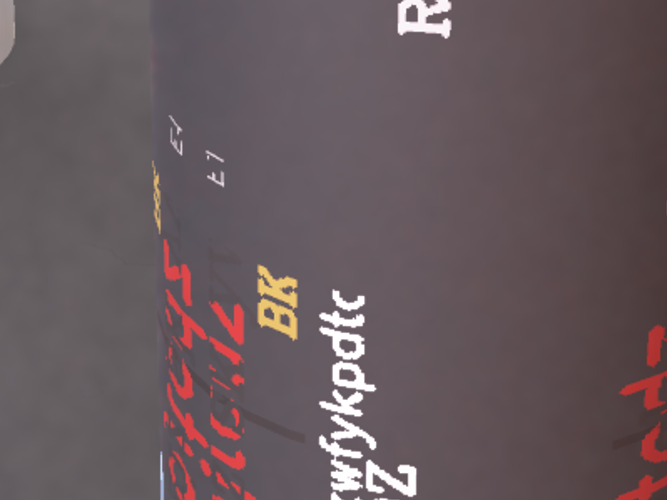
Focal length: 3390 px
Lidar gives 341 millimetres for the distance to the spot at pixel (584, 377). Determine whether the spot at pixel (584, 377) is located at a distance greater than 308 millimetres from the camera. yep
